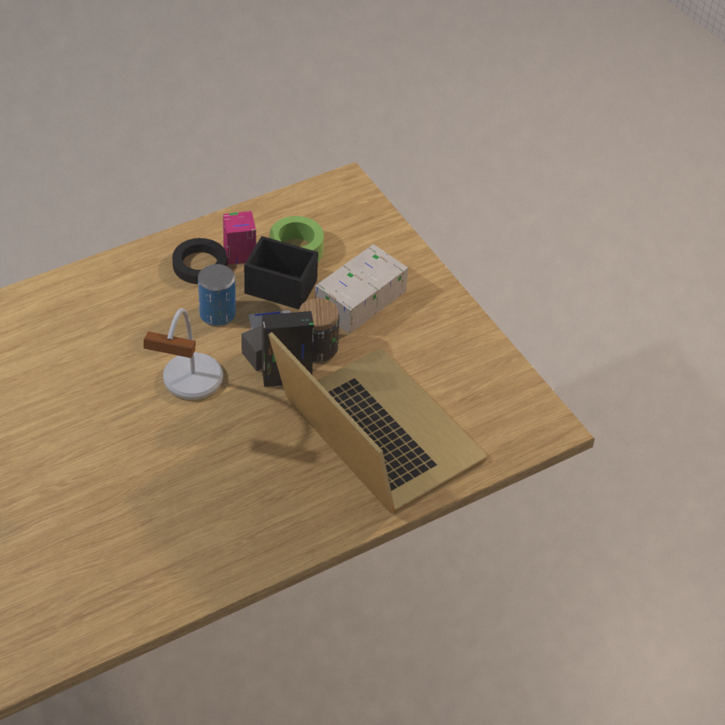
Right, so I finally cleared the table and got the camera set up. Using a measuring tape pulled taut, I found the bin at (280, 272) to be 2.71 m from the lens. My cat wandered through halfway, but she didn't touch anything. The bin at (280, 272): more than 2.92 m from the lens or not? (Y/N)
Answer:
N.
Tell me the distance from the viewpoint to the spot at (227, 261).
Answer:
2.72 m.
